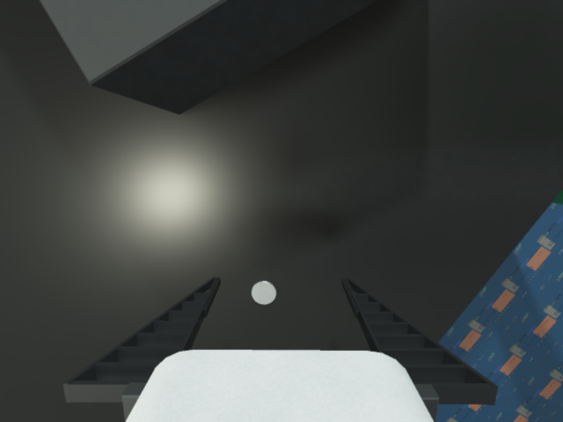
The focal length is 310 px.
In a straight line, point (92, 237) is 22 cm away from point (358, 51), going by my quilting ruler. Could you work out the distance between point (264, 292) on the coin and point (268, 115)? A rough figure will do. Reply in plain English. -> The distance from point (264, 292) on the coin to point (268, 115) is 12 cm.
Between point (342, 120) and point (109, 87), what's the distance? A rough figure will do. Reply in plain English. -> In the real scene, point (342, 120) and point (109, 87) are separated by 13 cm, point to point.
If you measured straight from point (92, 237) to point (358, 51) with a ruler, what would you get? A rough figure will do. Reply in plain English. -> Going straight from point (92, 237) to point (358, 51) covers 22 cm.
